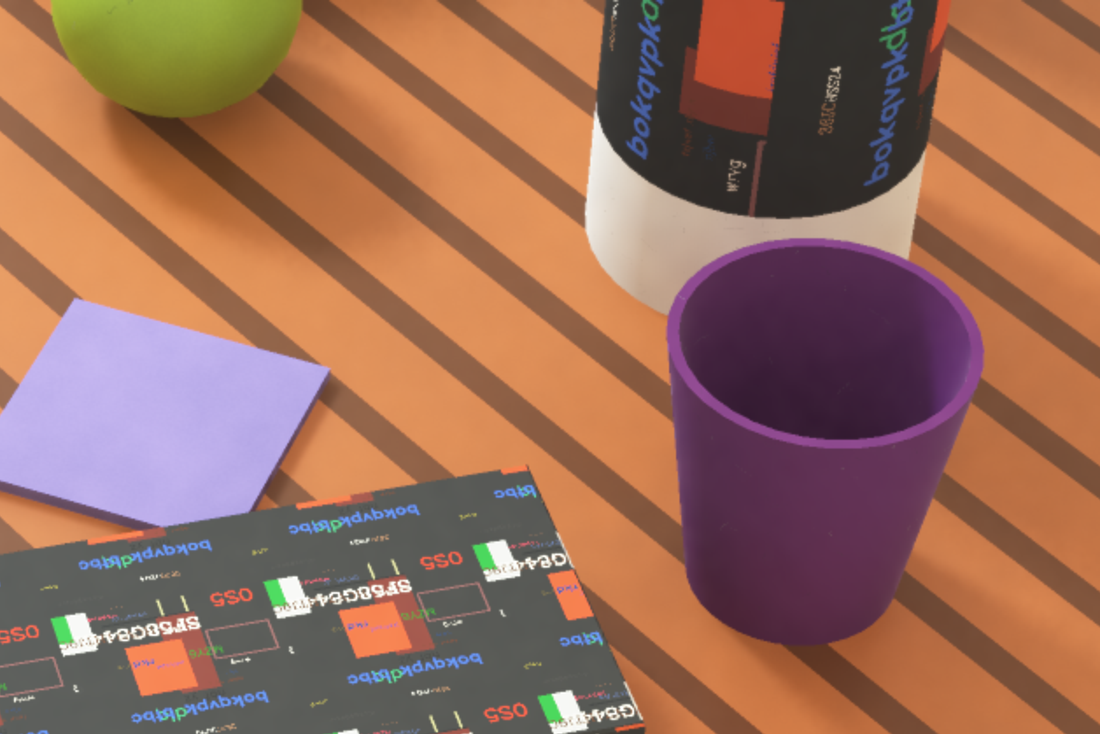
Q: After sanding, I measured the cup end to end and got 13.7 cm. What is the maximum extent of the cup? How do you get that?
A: Actual size ≈ 13.7 cm (given)
There's nothing to calculate: the length is 13.7 cm.
